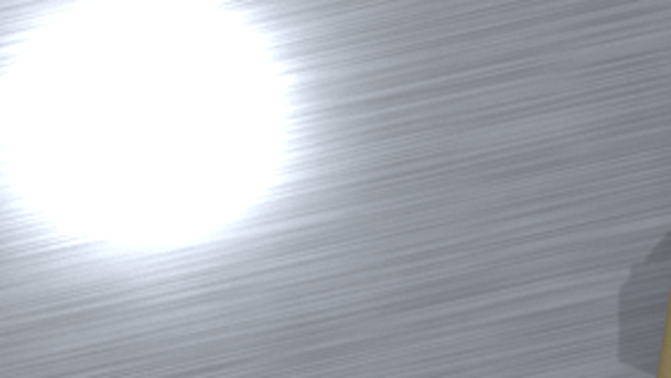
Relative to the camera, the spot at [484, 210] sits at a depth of 20.6 cm.
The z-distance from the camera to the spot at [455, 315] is 21.1 cm.
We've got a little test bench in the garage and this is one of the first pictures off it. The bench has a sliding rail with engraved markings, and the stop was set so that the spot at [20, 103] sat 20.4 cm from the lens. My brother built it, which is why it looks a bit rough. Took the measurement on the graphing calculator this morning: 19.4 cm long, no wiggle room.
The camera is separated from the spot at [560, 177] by 18.7 cm.
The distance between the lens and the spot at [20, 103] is 20.4 cm.
